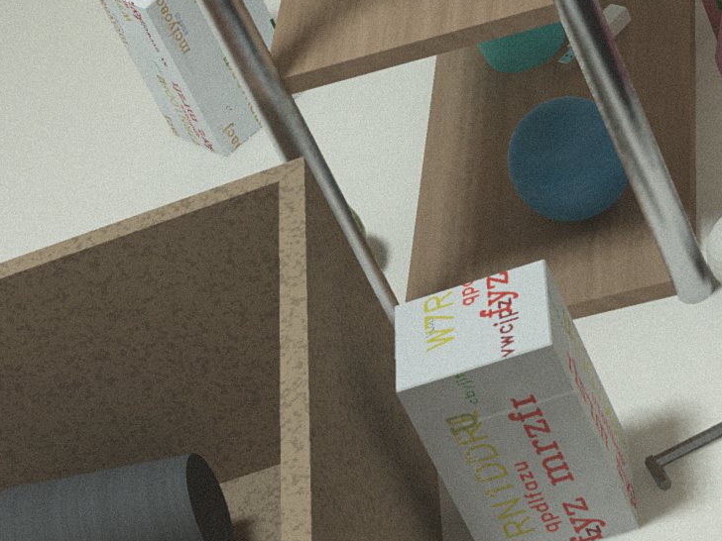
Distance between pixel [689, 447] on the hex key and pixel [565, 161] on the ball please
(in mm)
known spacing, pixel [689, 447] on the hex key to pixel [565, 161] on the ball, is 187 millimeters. 187 mm
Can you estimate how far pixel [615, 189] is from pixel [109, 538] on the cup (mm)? 328 mm
